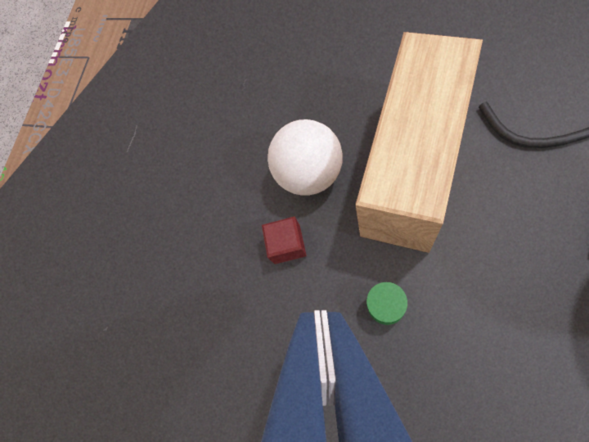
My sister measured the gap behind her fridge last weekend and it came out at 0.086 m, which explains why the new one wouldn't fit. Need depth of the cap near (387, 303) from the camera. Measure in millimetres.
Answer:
192
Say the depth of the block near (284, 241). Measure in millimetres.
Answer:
208
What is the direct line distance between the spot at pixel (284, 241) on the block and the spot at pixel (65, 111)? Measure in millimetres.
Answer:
198
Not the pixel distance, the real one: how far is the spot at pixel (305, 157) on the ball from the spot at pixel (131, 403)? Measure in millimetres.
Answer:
157
